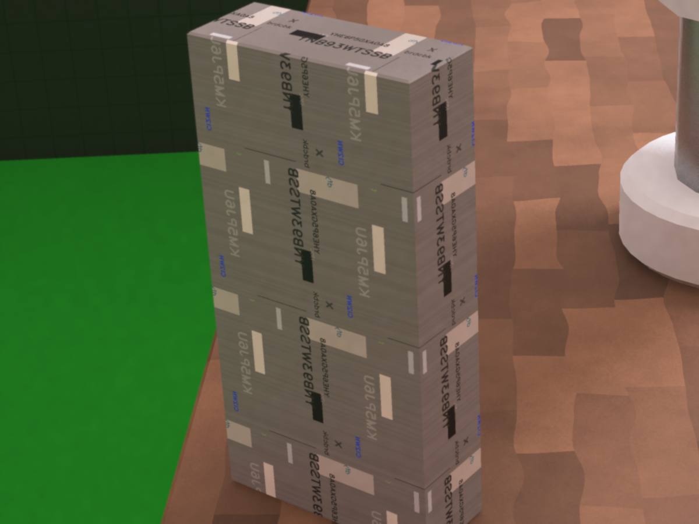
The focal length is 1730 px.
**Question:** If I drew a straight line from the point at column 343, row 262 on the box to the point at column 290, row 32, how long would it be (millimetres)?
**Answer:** 78

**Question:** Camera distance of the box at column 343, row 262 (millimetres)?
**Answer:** 573

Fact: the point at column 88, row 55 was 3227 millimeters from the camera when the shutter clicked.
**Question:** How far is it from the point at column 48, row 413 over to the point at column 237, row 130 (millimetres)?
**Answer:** 1982

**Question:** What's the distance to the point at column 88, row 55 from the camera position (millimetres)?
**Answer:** 3227

